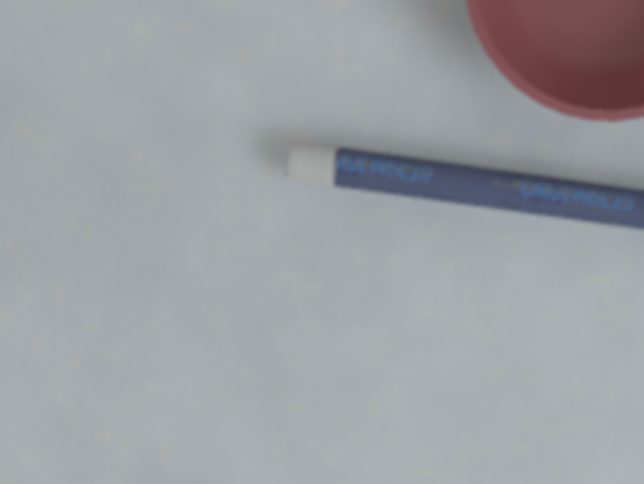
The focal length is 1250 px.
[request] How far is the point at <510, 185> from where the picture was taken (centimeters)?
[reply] Roughly 35.3 cm
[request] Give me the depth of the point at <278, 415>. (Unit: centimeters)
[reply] Roughly 37.8 cm
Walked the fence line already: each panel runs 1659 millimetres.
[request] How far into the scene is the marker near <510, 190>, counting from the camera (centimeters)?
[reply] Roughly 35.3 cm
